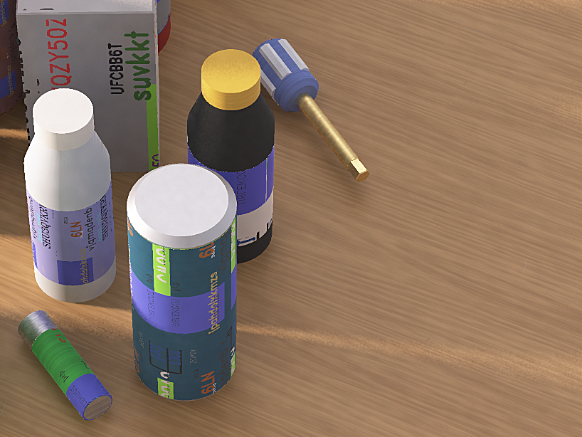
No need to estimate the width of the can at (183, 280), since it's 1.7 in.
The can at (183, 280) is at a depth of 38.6 in.
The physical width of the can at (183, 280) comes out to 1.7 in.
